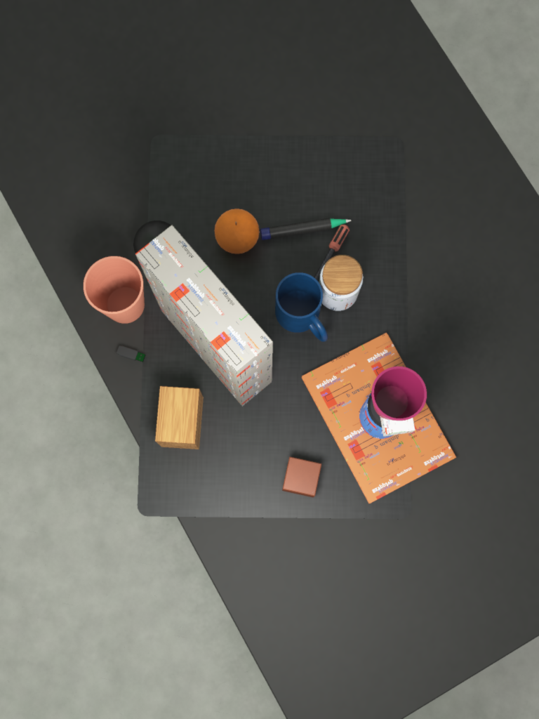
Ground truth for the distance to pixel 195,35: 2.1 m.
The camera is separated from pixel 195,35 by 2.1 m.
